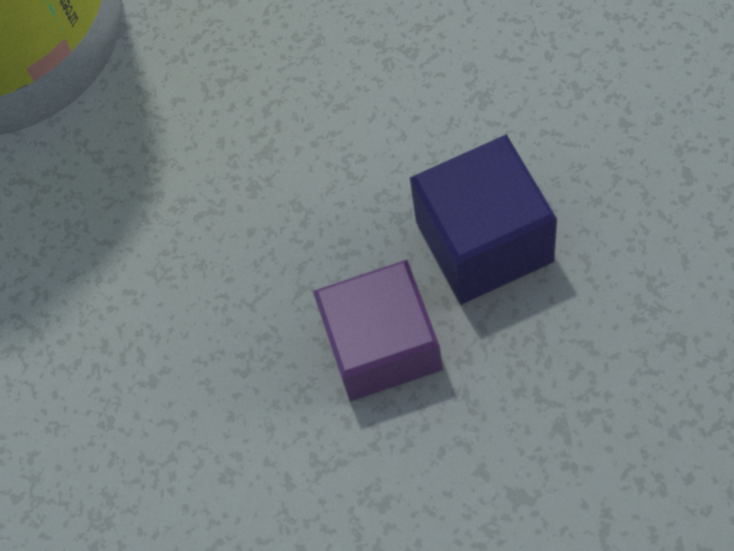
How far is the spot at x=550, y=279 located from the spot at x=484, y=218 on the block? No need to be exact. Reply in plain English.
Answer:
They're about 3 cm apart.
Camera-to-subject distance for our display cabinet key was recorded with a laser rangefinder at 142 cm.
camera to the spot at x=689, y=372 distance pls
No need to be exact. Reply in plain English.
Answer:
It's 28 cm away.
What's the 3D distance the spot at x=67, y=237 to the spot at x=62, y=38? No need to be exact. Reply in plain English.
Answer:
Close to 5 cm.
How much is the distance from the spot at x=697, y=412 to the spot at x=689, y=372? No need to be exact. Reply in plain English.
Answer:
Just about 1 cm.
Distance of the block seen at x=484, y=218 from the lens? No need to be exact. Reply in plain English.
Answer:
It's 27 cm away.
